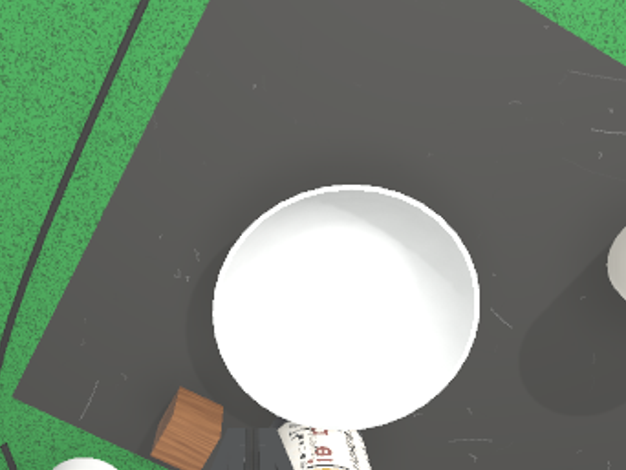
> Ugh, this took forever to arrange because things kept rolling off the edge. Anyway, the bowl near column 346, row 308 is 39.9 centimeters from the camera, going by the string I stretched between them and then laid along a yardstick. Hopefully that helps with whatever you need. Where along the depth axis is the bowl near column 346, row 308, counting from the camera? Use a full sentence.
Along the camera's viewing axis, the bowl near column 346, row 308 is 39.9 centimeters out.
